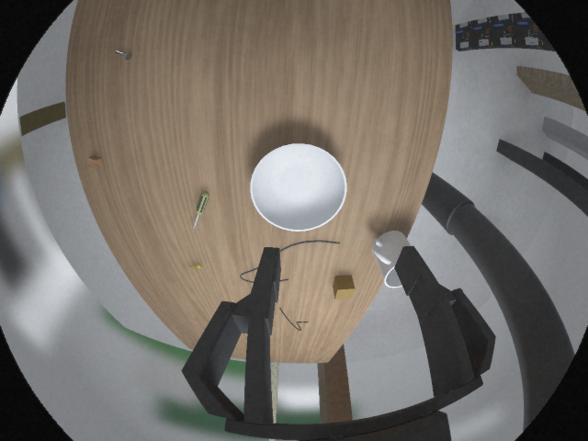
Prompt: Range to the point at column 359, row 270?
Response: I'd estimate 15.9 in.

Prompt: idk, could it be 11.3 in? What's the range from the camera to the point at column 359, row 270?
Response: Estimated at 15.9 in.

